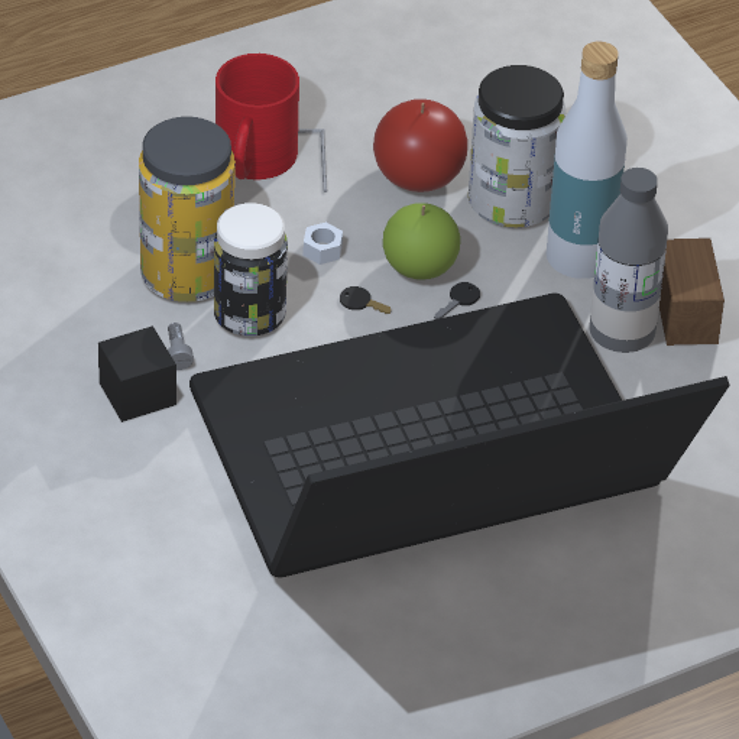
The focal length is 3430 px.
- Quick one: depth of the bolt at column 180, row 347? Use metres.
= 2.87
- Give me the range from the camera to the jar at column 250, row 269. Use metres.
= 2.85
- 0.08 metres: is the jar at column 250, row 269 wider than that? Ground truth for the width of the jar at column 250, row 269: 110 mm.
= Yes.
